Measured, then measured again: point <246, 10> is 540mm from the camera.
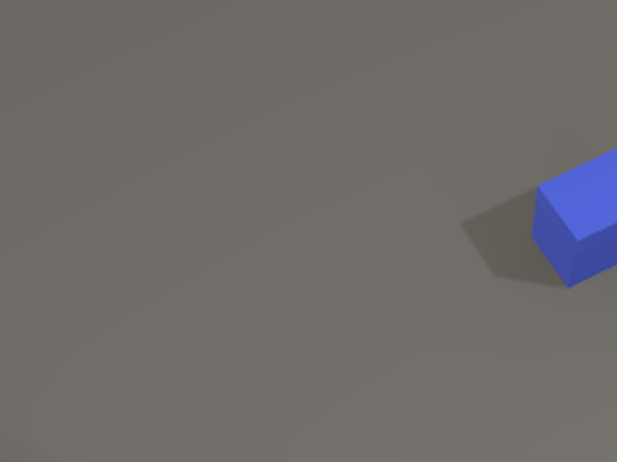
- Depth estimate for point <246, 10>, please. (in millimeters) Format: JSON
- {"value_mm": 540}
